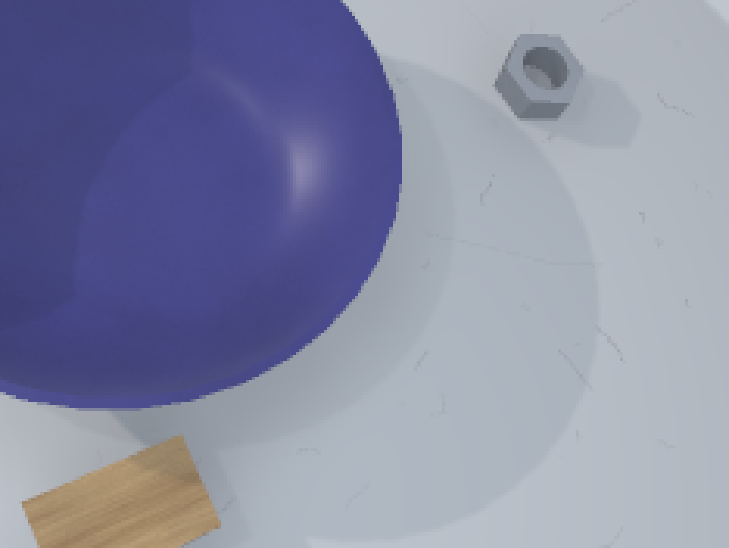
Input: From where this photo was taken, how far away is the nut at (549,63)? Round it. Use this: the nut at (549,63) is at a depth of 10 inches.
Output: 10 inches, going by the figure you gave.
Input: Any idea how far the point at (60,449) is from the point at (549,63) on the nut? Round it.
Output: Straight line: 7 inches.
